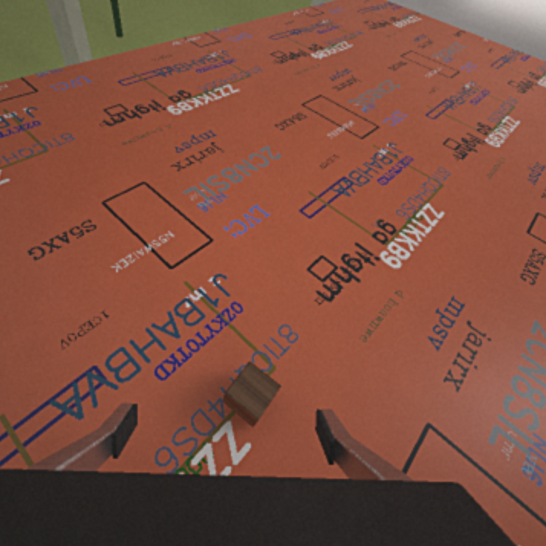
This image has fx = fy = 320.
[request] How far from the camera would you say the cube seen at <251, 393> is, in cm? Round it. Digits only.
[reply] 23
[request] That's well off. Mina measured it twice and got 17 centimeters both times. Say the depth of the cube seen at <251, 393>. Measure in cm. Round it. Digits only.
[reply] 17
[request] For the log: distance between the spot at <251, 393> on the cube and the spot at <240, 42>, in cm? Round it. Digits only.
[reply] 52
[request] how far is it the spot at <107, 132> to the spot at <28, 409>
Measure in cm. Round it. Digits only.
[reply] 26
